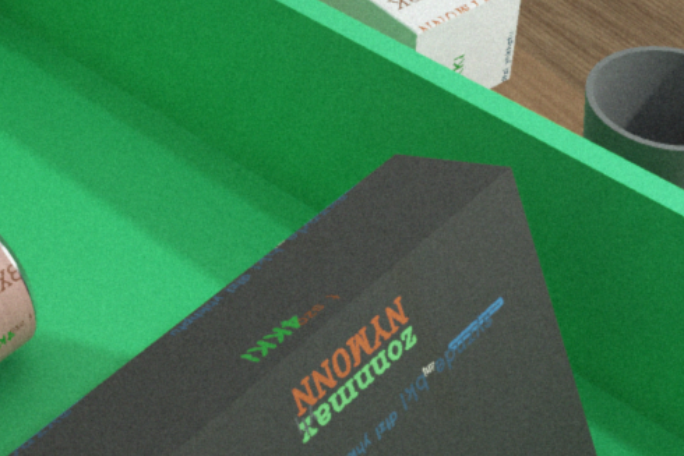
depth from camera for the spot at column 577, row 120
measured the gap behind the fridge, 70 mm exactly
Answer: Around 762 mm.
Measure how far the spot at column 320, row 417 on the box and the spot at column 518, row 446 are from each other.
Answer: Around 105 mm.
